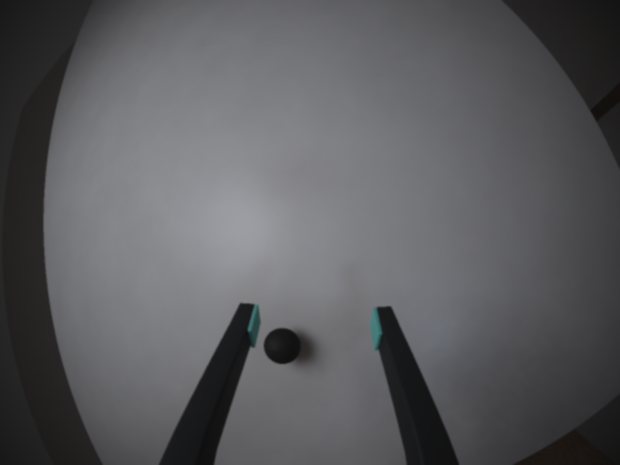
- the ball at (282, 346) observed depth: 21.6 cm
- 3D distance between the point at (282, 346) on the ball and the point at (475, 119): 27.9 cm
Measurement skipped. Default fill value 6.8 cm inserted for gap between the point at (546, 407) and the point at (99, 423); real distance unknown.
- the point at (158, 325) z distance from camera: 28.5 cm
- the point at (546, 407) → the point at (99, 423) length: 63 cm
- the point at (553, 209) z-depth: 20 cm
